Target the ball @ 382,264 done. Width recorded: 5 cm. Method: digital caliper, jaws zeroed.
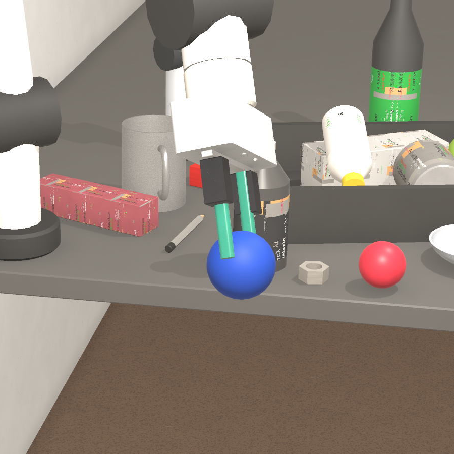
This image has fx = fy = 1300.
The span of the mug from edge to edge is 8 cm.
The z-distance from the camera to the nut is 143 cm.
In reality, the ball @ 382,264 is 5 cm wide.
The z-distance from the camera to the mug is 161 cm.
